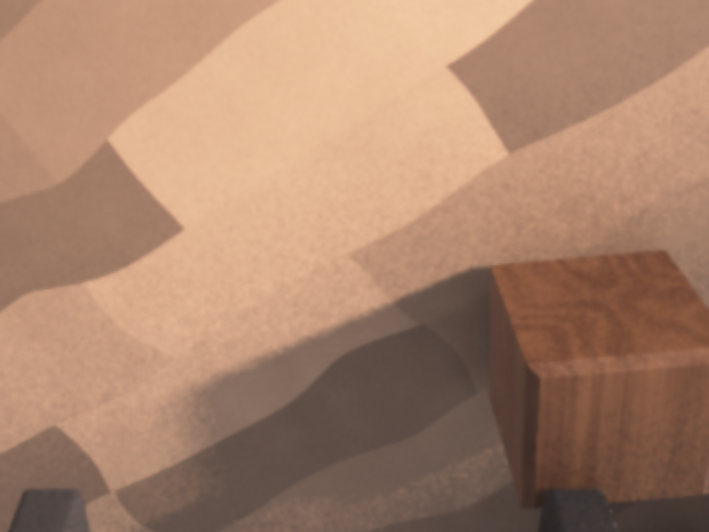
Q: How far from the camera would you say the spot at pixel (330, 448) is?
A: around 14.6 centimetres
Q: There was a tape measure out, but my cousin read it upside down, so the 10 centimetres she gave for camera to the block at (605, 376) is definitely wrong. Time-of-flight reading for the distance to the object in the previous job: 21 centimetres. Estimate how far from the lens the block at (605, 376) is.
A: around 10.7 centimetres
